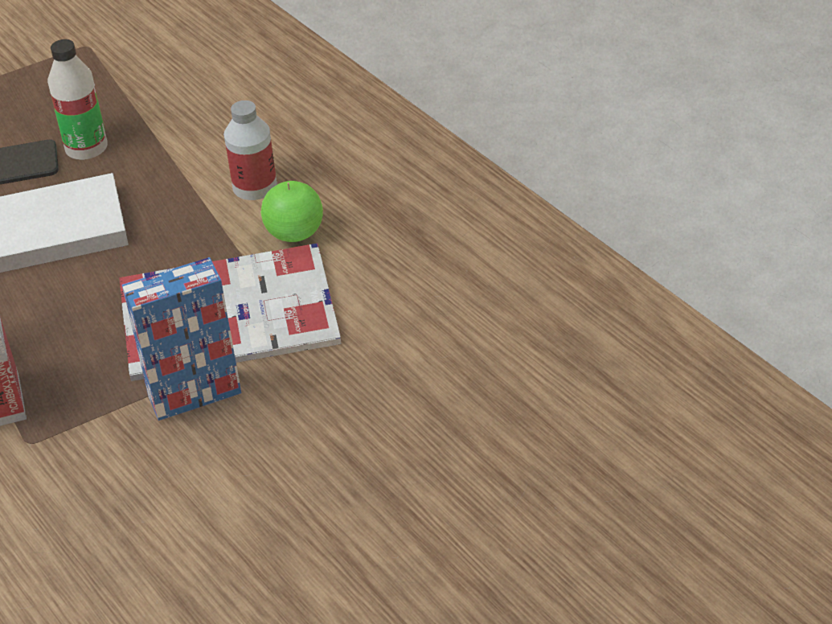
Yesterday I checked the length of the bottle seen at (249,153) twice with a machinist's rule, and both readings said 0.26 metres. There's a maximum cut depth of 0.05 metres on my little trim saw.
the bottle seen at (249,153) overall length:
0.26 metres
